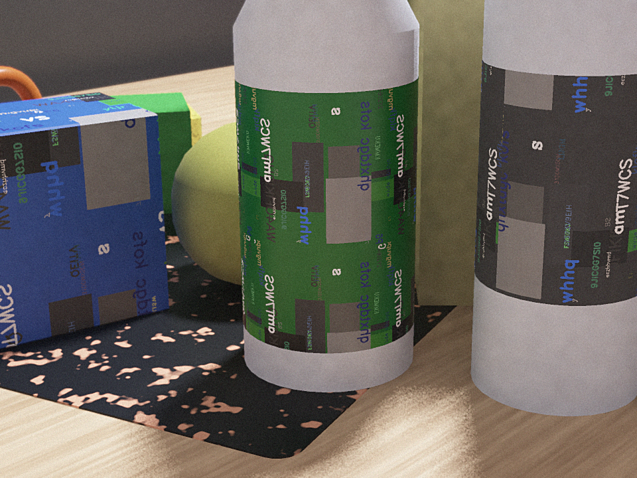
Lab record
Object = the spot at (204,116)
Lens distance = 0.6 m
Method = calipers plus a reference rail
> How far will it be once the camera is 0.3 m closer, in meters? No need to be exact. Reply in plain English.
That would be 0.3 m.
